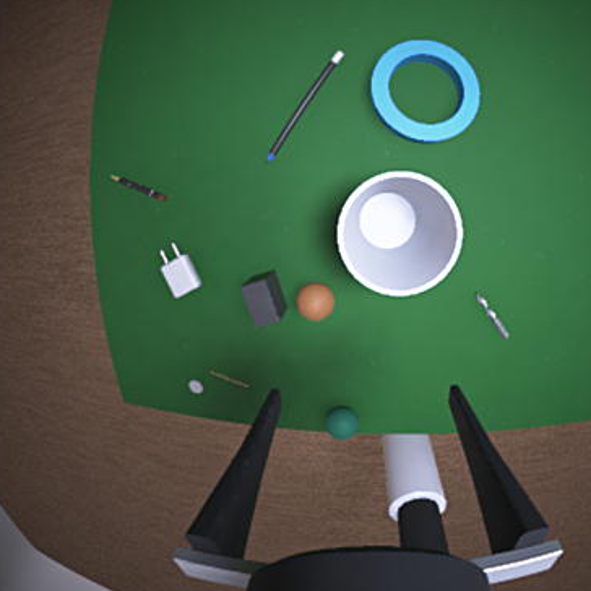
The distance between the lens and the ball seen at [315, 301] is 33.6 cm.
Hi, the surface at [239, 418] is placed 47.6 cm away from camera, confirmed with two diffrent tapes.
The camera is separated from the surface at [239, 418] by 47.6 cm.
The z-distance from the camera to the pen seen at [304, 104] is 32.8 cm.
